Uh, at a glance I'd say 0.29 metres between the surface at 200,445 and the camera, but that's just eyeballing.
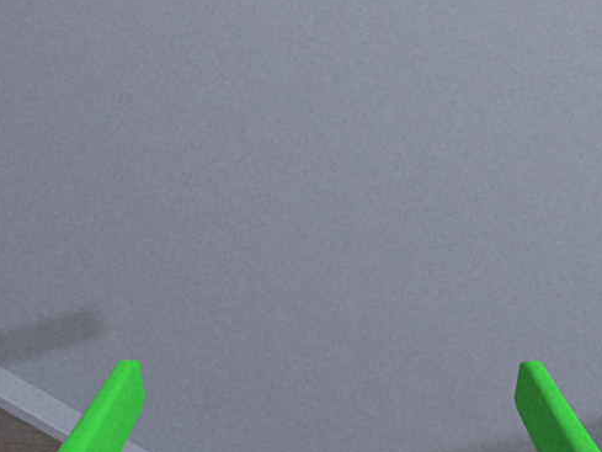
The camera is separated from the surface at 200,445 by 0.238 metres.
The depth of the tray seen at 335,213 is 0.201 metres.
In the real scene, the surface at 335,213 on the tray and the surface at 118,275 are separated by 0.091 metres, point to point.
